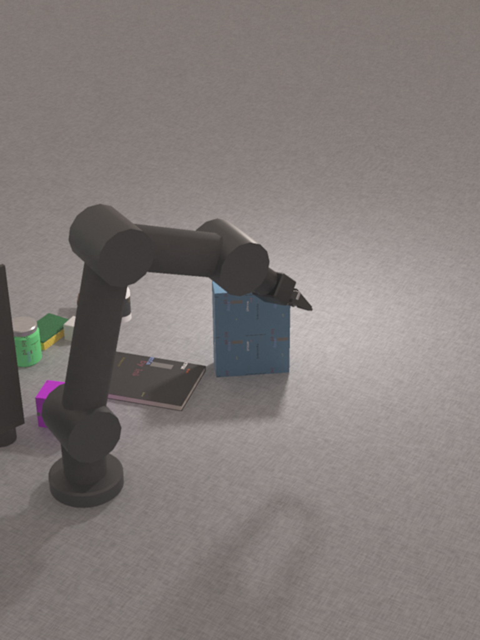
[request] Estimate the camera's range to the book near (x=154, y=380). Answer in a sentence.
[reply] In camera coordinates, the book near (x=154, y=380) has a depth of 2.57m.
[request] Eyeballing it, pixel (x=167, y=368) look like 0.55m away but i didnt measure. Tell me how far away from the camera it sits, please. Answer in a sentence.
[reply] Pixel (x=167, y=368) has a depth from the camera of 2.61m.
